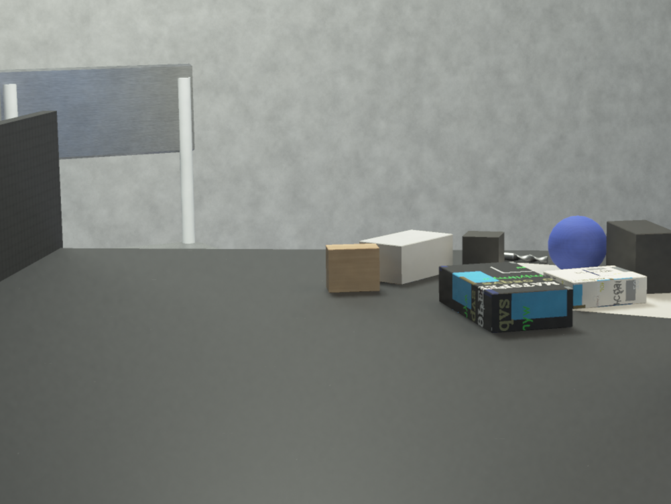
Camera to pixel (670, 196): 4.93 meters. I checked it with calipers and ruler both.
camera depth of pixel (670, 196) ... 4.93 meters
